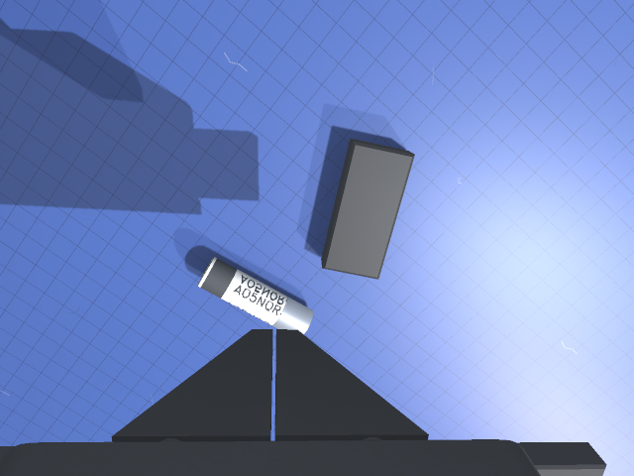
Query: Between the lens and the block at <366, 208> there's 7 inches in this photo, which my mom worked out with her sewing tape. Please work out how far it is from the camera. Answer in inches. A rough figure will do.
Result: 7 inches.
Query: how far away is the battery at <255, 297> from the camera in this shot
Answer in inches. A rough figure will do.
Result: Roughly 7 inches.
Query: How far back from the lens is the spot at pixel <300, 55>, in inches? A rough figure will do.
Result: Roughly 7 inches.
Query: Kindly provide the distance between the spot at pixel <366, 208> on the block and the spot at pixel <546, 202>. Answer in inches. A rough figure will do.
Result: Roughly 3 inches.
